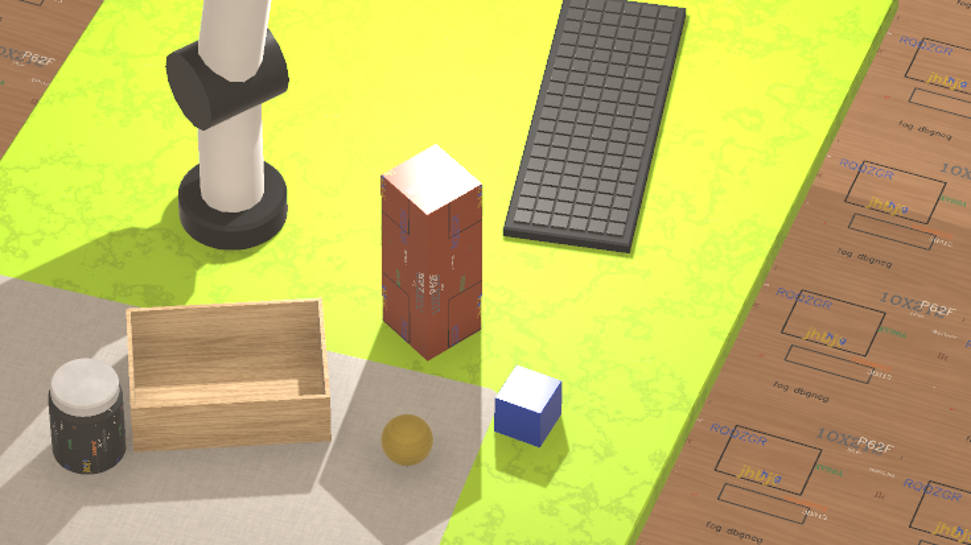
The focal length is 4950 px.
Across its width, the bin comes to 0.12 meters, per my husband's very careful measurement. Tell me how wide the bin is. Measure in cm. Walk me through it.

Real size = 12.0 cm (your figure)
Answer: 12.0 cm
